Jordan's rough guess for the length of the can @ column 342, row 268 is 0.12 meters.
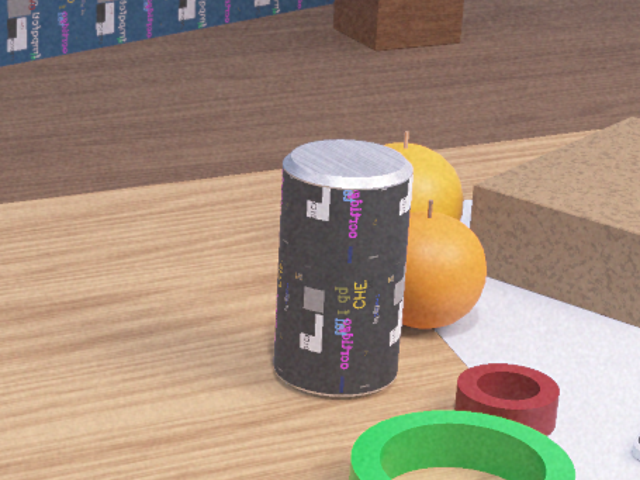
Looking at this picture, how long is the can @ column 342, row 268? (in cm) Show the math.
Distance ≈ 86.6 cm
Opposite edges: (330, 399), (350, 139)
Apparent size = √((350 − 330)² + (399 − 139)²) = 261 px
Focal length ≈ 1680 px
Actual size = distance × apparent size ÷ focal length = 86.6 × 261 ÷ 1680 = 13.5 cm
